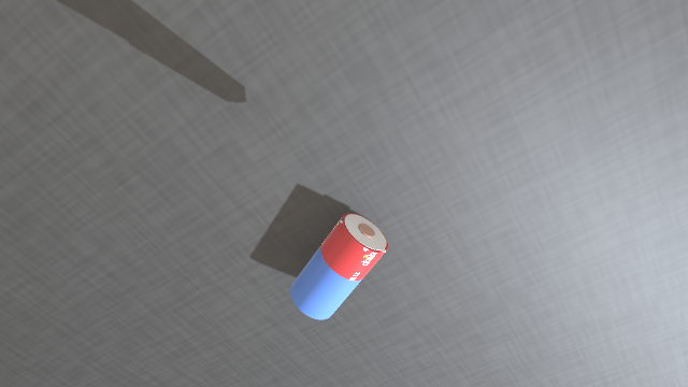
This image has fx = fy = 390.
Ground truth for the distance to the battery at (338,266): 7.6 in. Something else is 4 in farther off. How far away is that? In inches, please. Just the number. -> 11.6
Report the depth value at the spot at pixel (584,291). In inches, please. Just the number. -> 9.4
